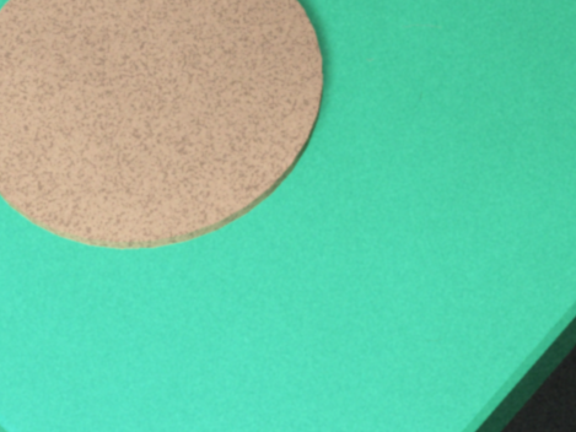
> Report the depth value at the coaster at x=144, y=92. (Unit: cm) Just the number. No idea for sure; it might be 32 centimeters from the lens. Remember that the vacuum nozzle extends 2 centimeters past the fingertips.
41.2
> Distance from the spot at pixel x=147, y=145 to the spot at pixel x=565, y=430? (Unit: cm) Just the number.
87.3
